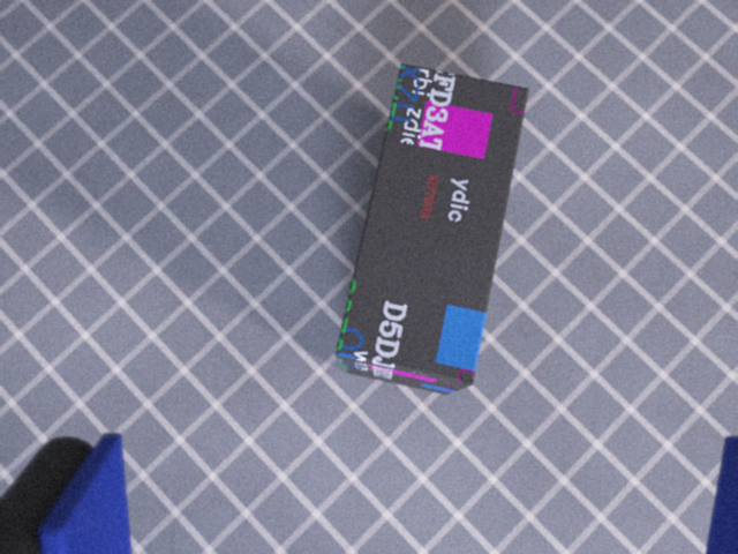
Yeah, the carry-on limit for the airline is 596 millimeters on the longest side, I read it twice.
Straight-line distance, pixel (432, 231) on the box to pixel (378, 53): 128 millimeters.
